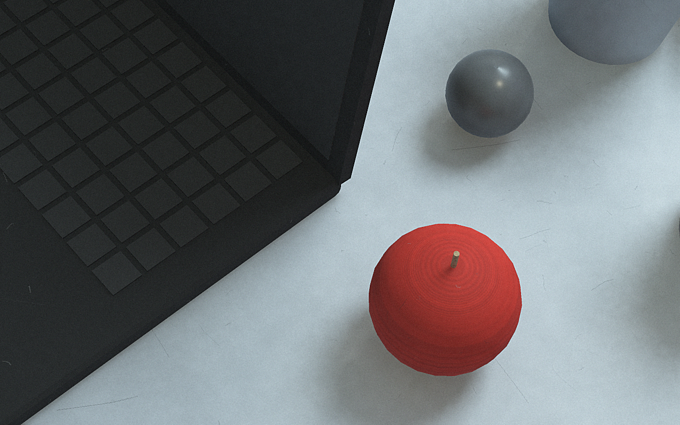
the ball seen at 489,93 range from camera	64 cm
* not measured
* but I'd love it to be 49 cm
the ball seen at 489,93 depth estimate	64 cm
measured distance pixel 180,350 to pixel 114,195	8 cm
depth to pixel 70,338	60 cm
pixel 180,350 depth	61 cm
